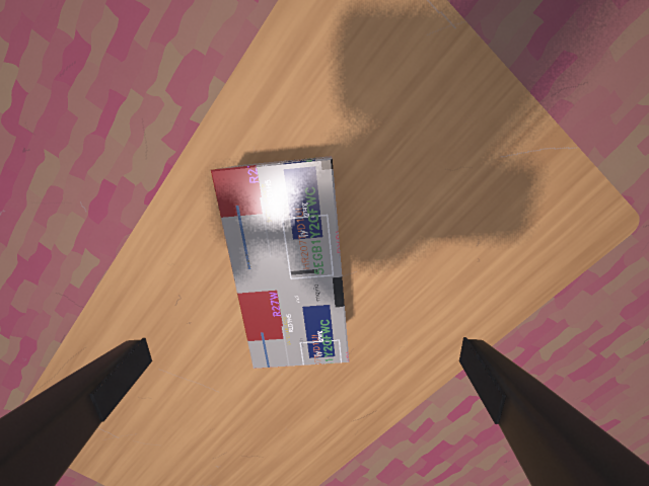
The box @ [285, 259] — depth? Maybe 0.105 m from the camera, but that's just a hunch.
0.134 m

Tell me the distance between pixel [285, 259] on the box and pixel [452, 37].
0.134 m

